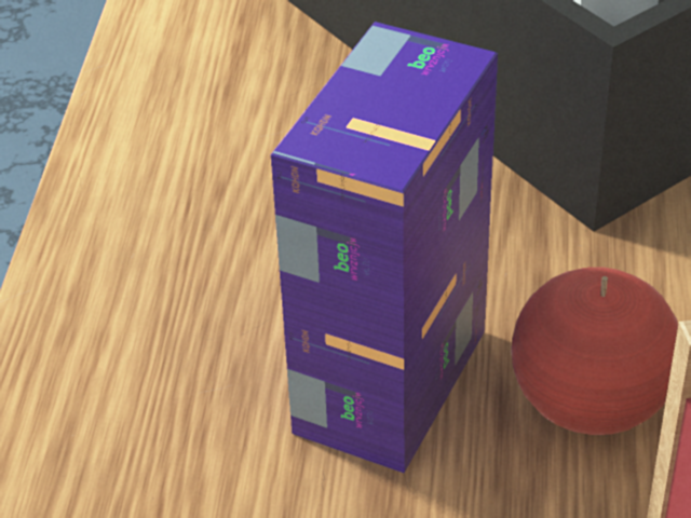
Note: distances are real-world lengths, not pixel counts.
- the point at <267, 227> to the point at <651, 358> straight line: 9.6 in
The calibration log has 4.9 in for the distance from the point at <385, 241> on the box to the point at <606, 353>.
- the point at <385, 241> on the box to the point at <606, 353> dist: 4.9 in
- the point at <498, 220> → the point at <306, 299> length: 8 in
